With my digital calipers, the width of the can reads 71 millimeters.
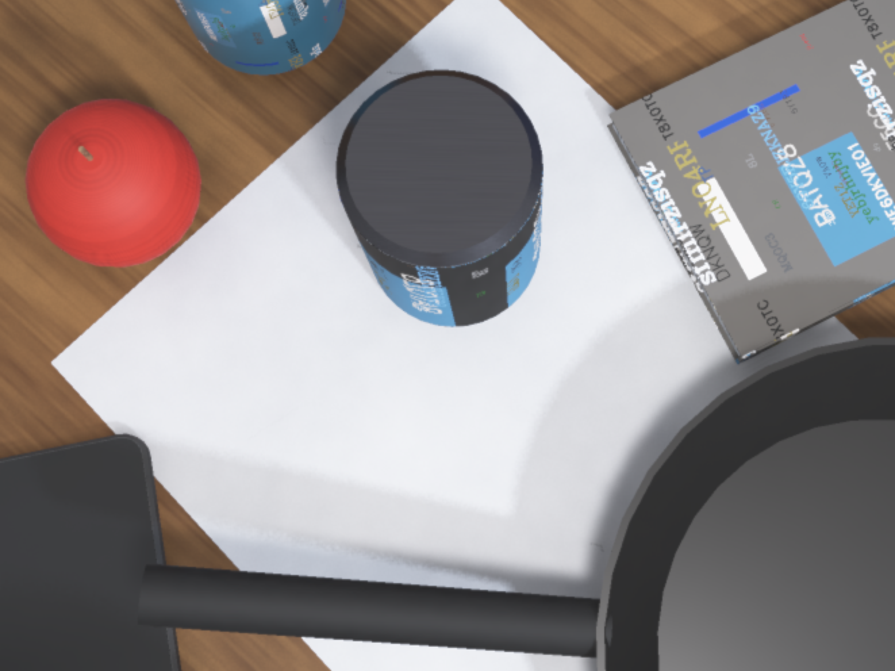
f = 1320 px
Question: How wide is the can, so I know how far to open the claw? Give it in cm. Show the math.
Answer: Actual span ~ 7.1 cm (as stated)
There's nothing to calculate: the width is 7.1 cm.
